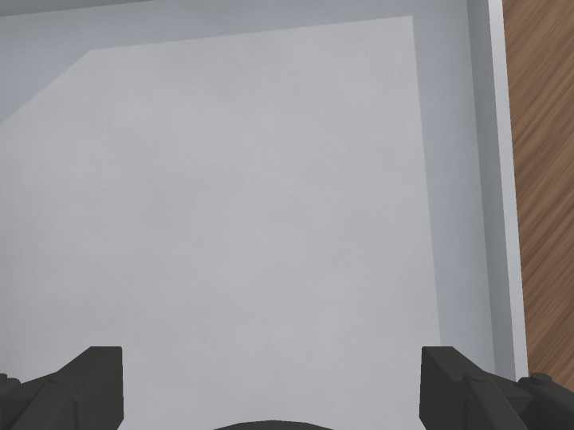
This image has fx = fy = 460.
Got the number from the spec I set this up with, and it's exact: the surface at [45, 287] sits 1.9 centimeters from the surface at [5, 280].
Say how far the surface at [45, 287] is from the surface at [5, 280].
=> The vector from the surface at [45, 287] to the surface at [5, 280] has a length of 1.9 centimeters.
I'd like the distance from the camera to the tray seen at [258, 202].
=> The distance between the lens and the tray seen at [258, 202] is 21.9 centimeters.
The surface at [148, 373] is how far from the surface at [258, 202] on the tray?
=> The surface at [258, 202] on the tray and the surface at [148, 373] are 10 centimeters apart.
